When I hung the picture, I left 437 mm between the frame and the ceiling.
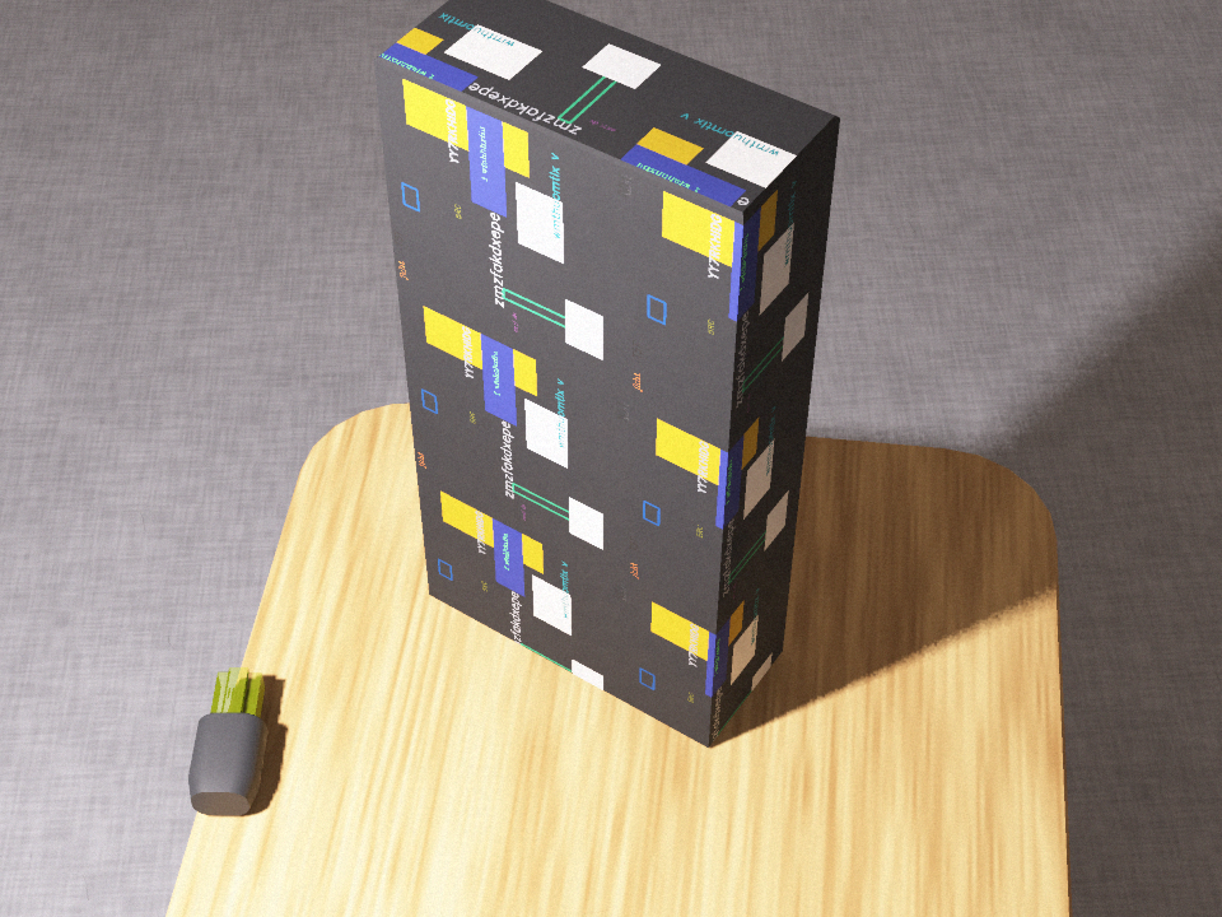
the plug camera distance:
504 mm.
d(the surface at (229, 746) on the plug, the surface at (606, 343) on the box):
152 mm.
